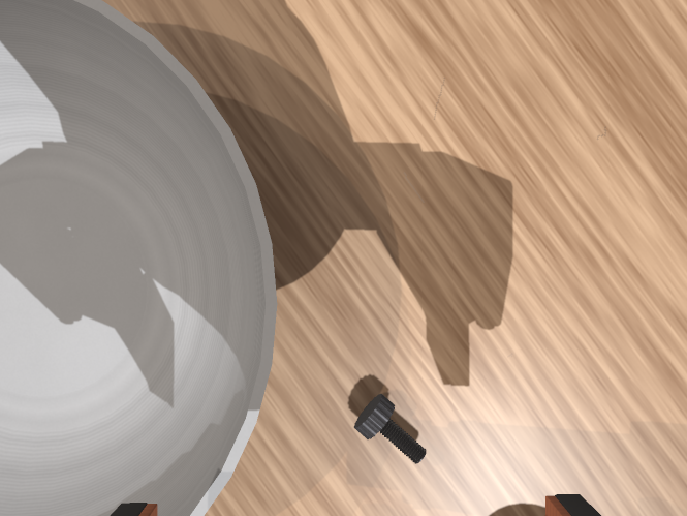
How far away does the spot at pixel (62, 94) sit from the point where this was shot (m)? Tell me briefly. 0.16m from the camera.
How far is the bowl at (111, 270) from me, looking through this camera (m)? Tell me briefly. Roughly 0.18m from the viewpoint.
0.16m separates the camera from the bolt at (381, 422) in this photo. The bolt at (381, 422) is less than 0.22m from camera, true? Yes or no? Yes
